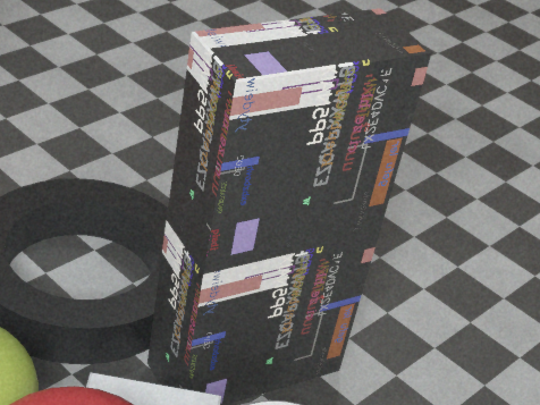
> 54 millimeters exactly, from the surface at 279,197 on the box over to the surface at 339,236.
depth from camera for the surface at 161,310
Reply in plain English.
The camera sees the surface at 161,310 at a depth of 567 millimeters.
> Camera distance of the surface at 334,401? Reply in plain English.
The z-distance from the camera to the surface at 334,401 is 604 millimeters.
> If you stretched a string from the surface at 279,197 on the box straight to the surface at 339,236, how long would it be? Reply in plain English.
Measured in 3D, the distance from the surface at 279,197 on the box to the surface at 339,236 is 54 millimeters.
